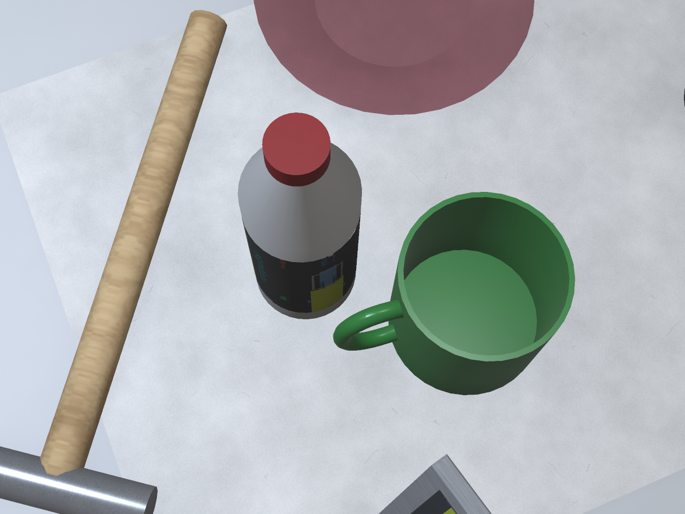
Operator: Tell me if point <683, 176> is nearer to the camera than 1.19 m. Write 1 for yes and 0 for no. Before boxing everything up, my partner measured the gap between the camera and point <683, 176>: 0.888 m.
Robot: 1
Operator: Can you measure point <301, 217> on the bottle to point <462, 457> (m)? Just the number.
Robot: 0.27
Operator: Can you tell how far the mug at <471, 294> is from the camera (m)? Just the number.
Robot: 0.846
